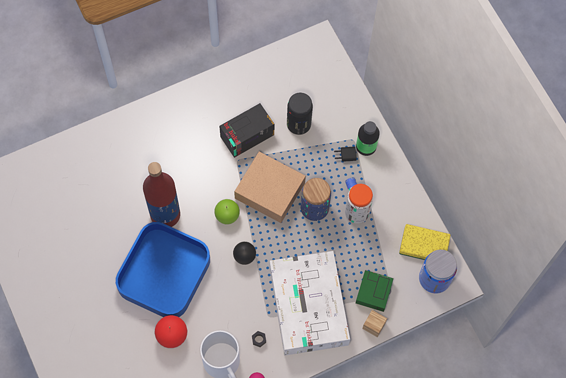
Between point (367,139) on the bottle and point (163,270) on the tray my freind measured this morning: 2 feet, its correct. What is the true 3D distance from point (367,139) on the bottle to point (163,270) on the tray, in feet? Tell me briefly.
It comes to 2 feet.
